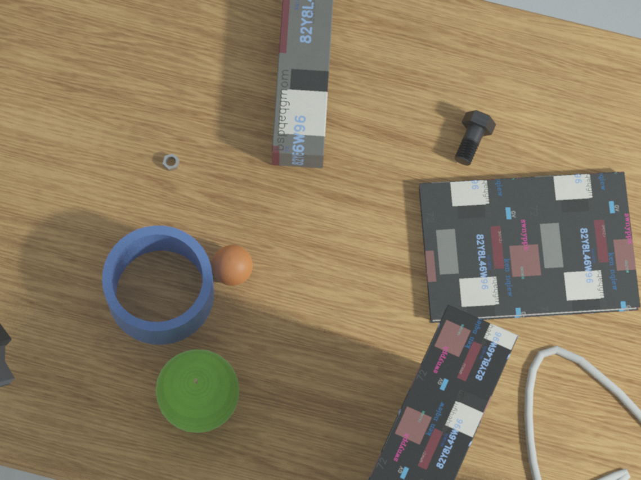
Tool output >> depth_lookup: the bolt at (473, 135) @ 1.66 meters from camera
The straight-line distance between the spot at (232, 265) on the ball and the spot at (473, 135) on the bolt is 0.24 meters.
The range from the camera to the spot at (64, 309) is 1.63 meters.
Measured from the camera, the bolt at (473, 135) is 1.66 meters away.
